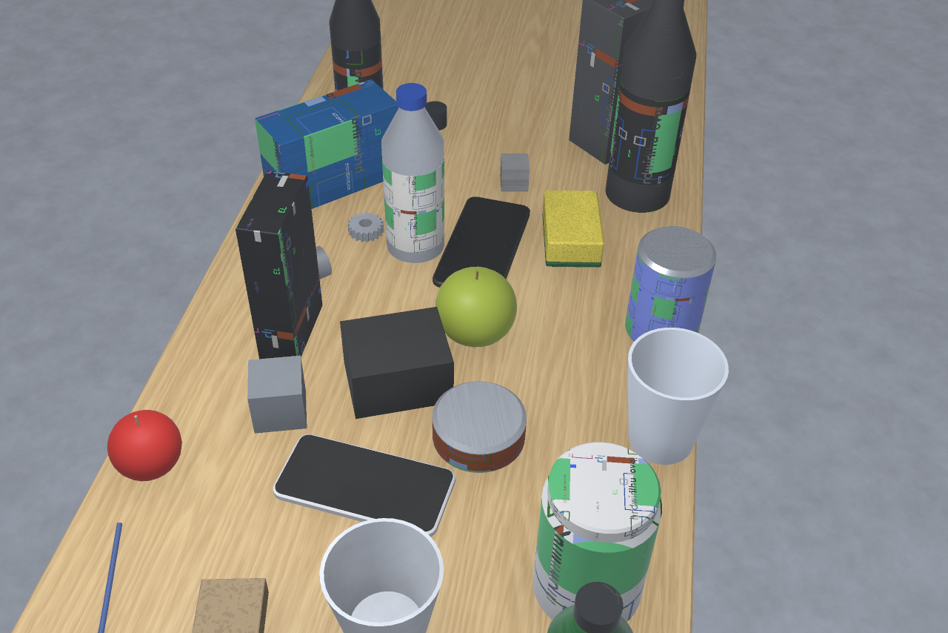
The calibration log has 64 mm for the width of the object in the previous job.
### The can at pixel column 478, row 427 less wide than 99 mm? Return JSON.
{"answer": true}

